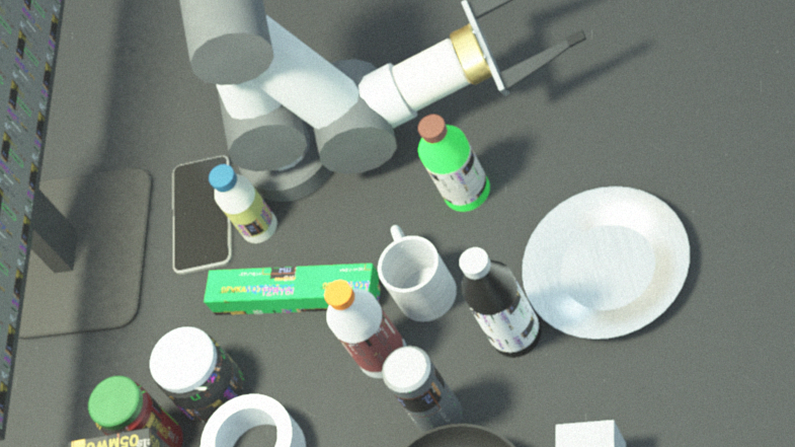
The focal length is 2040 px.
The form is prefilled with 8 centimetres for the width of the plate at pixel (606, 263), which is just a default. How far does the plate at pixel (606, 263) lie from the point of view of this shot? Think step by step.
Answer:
Real span ~ 18.8 cm
Edges: (527, 292), (685, 232)
Span in the image = sqrt((685 - 527)**2 + (292 - 232)**2) = 169 px
Distance = focal length * real span / span in the image = 2040 * 18.8 / 169 = 226.9 cm
